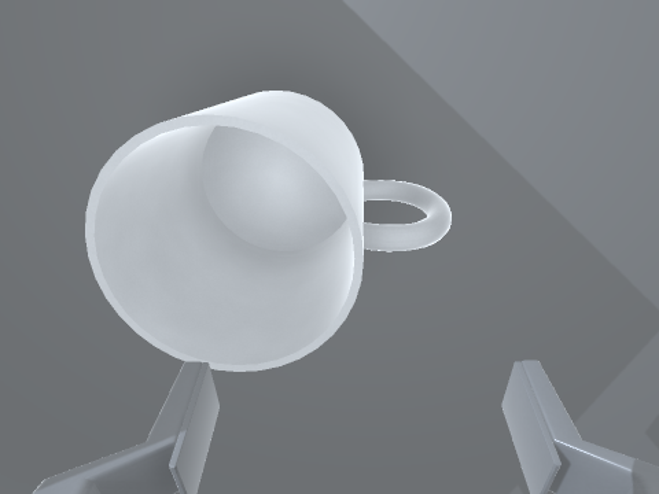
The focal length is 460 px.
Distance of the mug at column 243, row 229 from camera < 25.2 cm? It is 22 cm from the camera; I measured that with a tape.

yes

